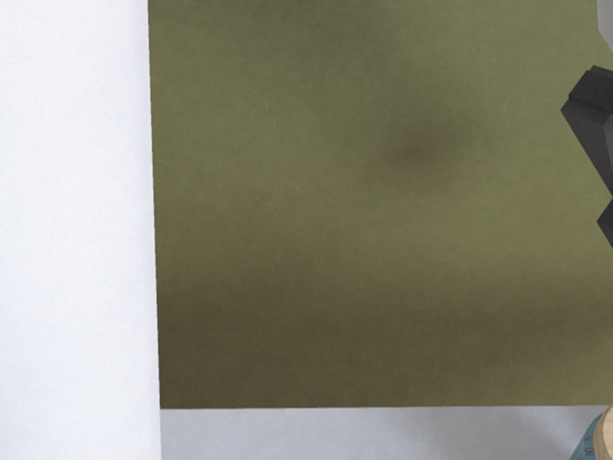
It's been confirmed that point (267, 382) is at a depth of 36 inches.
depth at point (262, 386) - 36.3 inches
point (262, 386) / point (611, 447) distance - 24.3 inches
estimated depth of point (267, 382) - 36 inches
